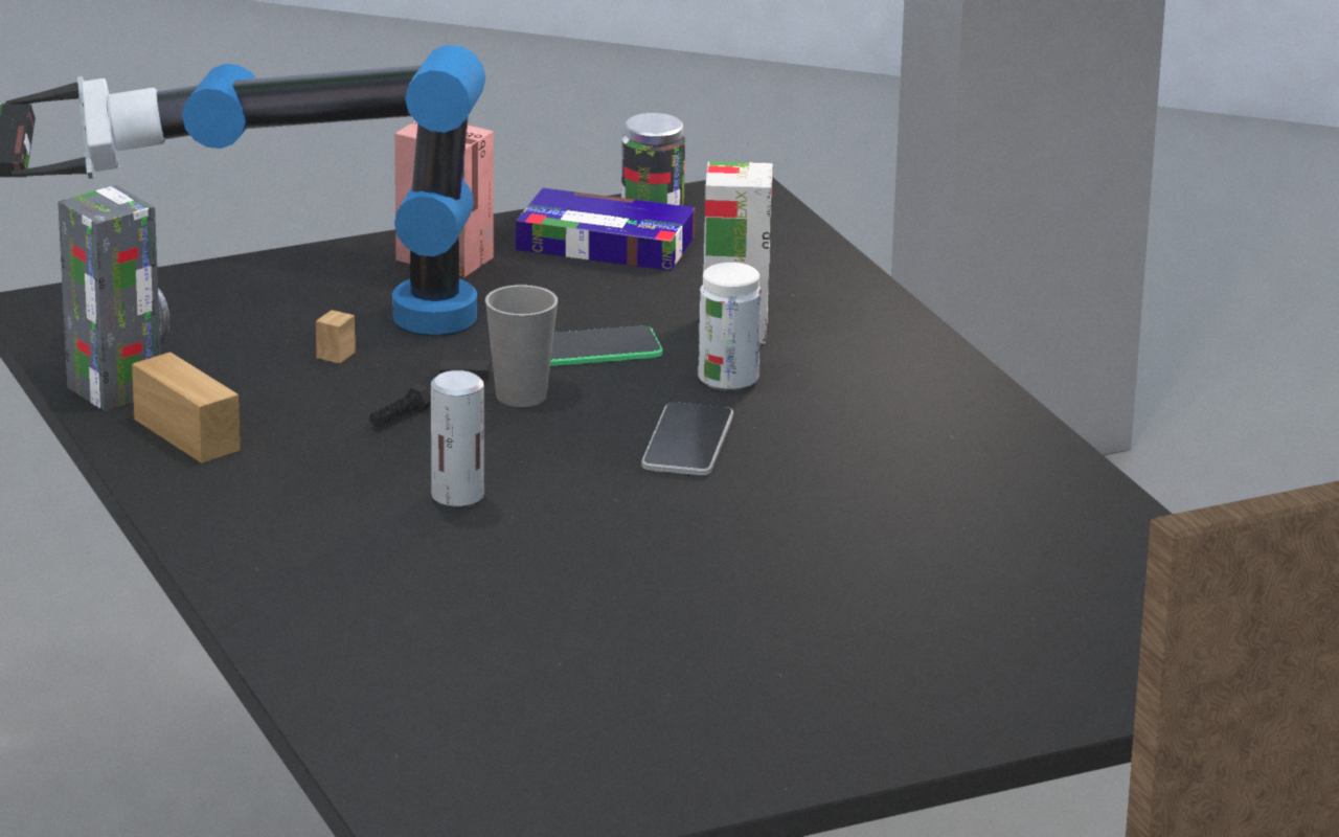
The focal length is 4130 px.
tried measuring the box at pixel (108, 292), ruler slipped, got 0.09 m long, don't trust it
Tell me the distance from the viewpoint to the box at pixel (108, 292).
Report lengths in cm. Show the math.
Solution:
Actual size: about 23.4 cm
Edge pixels: (105, 189), (116, 407)
Apparent size = sqrt((116 - 105)^2 + (407 - 189)^2) = 218 px
Distance from the camera = focal length * actual size / apparent size = 4130 * 23.4 / 218 = 443.3 cm
